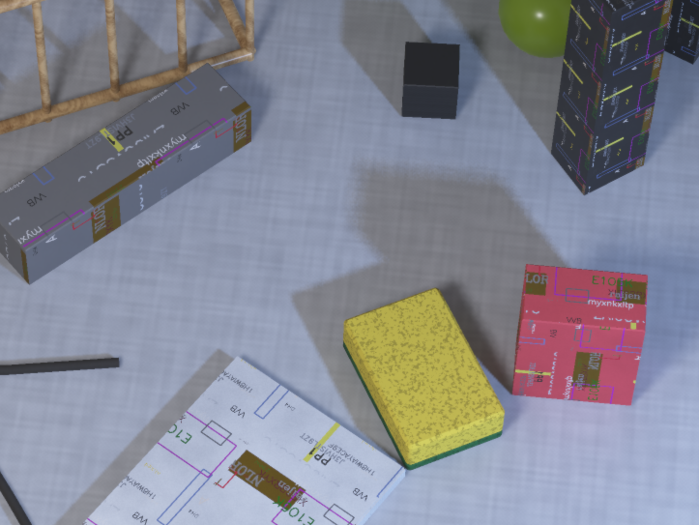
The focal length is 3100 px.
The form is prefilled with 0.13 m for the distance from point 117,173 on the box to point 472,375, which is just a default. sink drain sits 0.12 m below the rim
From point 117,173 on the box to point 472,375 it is 0.26 m.
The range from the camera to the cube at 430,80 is 1.95 m.
